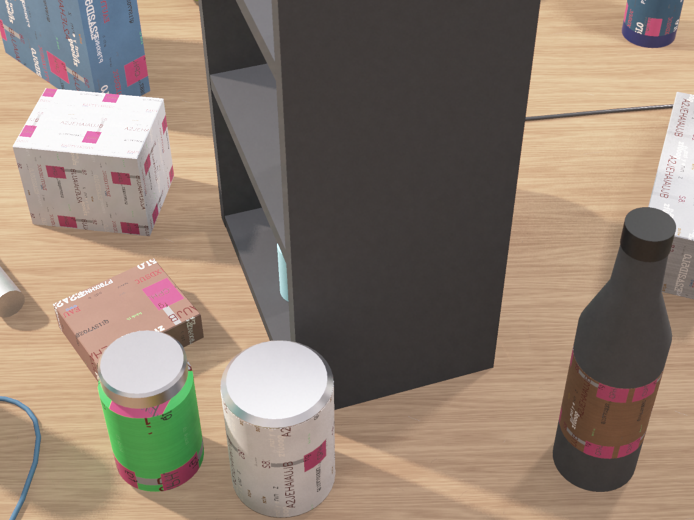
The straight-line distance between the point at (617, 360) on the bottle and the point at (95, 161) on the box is 0.467 meters.
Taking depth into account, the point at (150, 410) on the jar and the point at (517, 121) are 0.303 meters apart.
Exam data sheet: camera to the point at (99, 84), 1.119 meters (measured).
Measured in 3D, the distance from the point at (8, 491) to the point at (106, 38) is 0.457 meters.
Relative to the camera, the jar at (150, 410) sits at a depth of 0.768 meters.
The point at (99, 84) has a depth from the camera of 1.119 meters.
